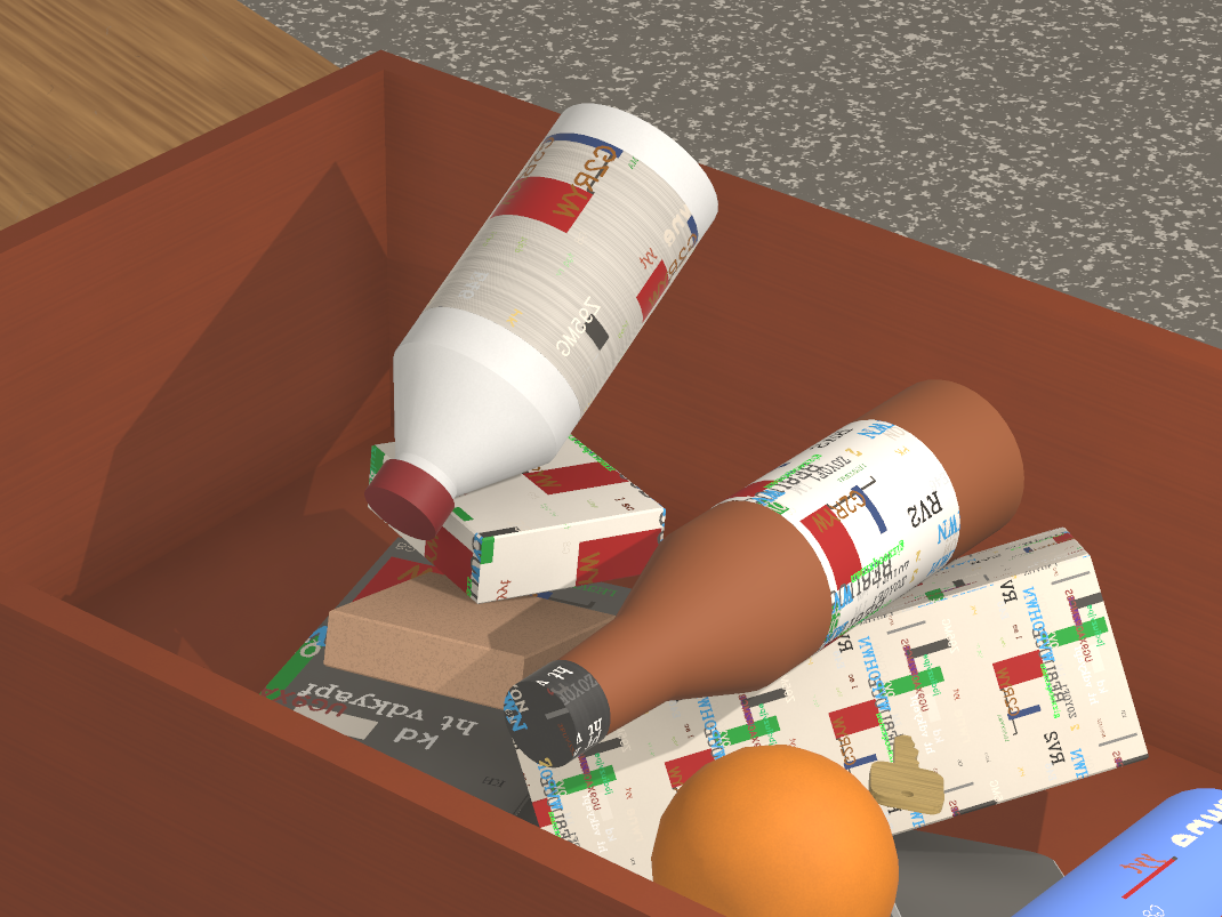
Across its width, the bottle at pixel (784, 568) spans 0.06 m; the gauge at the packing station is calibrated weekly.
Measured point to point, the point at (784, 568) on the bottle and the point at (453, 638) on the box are 0.14 m apart.
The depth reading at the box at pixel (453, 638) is 1.48 m.
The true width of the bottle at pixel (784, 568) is 0.06 m.
